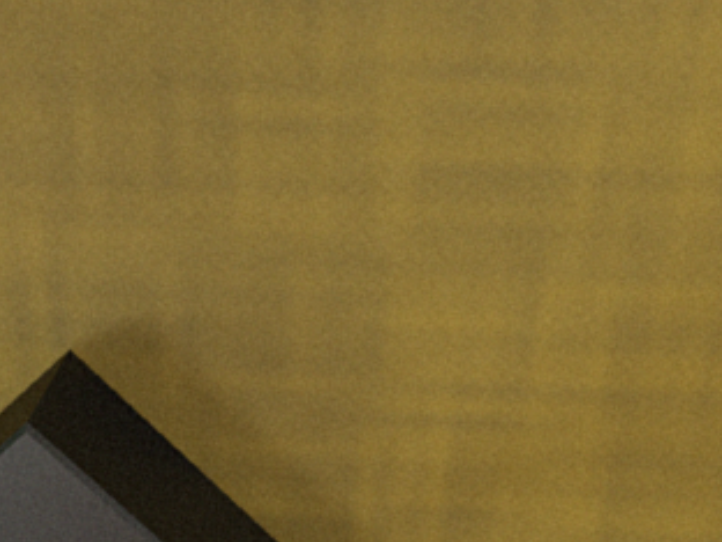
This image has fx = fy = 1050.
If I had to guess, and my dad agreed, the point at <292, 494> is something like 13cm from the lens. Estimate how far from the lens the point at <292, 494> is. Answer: 16.7cm, roughly.
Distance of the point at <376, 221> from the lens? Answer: It's 15.2cm away.
